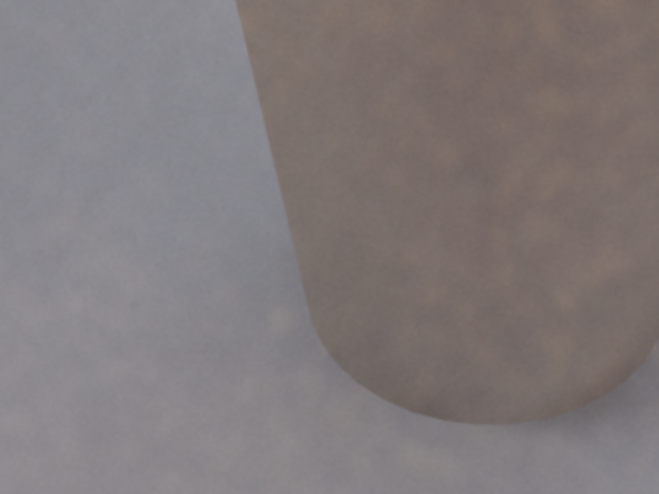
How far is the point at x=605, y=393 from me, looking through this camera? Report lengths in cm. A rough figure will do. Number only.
45
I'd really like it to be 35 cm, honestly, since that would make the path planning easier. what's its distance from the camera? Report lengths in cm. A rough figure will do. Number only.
45
